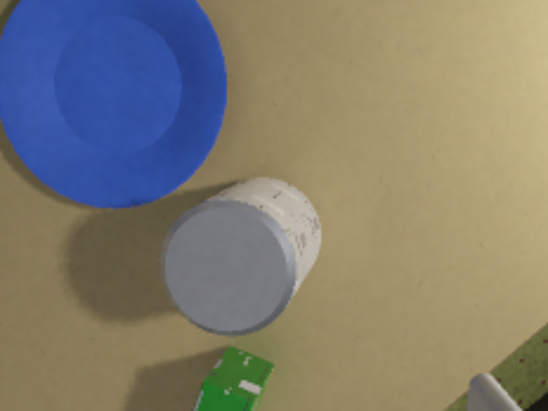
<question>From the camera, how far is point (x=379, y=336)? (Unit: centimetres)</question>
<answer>54.8 cm.</answer>
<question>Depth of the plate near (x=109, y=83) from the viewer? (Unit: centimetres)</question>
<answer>55.2 cm.</answer>
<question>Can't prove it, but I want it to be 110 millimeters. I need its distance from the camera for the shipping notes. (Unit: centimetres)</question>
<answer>55.2 cm.</answer>
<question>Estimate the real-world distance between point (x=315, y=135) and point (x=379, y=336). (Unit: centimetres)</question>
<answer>13.5 cm.</answer>
